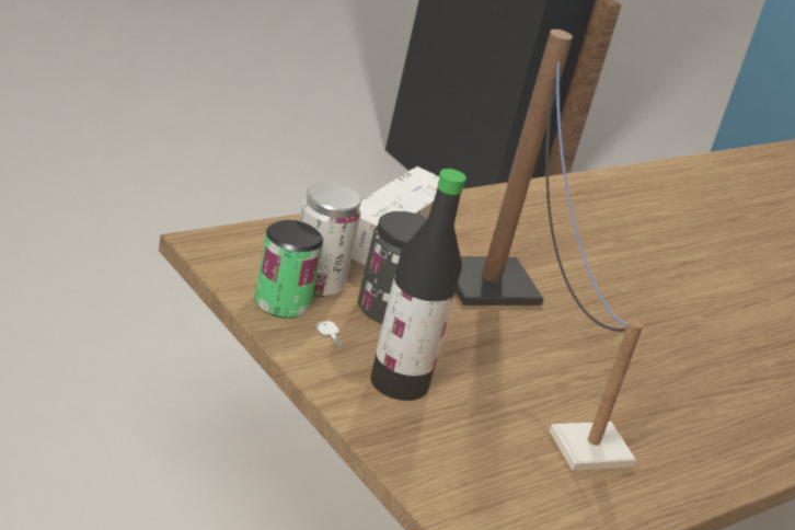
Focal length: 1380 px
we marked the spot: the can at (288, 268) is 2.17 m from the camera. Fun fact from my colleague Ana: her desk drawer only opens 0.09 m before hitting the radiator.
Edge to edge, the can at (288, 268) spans 0.09 m.
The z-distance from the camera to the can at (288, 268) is 2.17 m.
